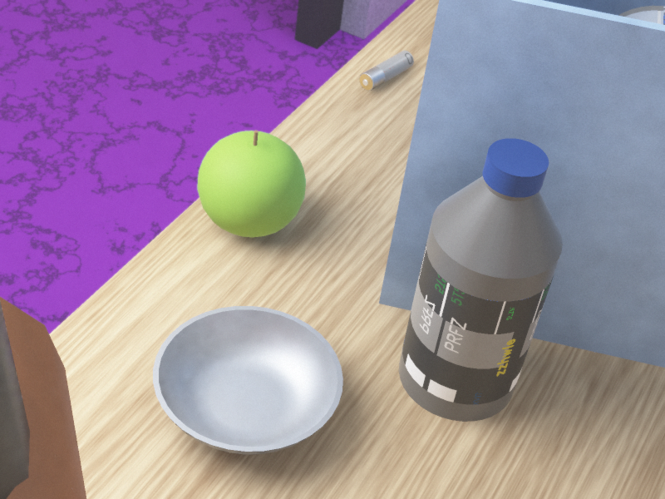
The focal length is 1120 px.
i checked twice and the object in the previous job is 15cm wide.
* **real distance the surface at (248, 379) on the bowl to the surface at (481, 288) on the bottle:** 15cm
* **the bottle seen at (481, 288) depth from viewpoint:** 56cm
